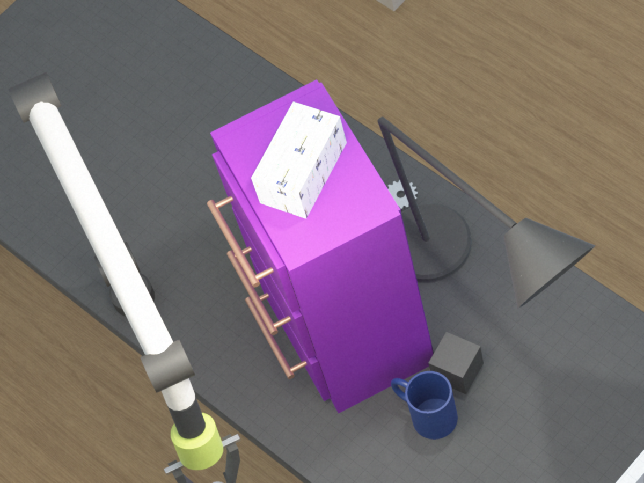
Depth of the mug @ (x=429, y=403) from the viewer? That's 10 ft.
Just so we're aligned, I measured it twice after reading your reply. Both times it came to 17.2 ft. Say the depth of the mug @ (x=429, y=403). That's 17.2 ft.
